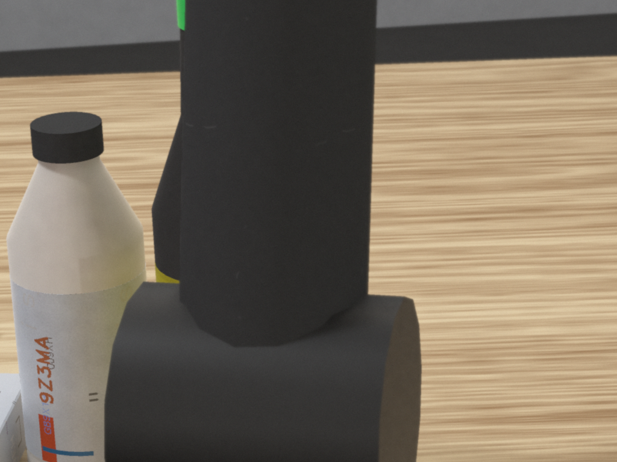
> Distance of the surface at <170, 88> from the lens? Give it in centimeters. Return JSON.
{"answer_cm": 140.1}
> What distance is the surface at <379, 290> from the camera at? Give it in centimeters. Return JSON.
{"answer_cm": 103.6}
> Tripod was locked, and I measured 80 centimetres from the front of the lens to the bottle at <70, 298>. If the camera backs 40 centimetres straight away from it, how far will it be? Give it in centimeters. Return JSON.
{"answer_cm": 120}
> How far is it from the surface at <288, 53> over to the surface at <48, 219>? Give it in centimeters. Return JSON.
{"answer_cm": 34.6}
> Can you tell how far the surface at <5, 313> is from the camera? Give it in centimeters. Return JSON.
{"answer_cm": 103}
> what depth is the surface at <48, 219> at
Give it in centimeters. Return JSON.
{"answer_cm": 79.6}
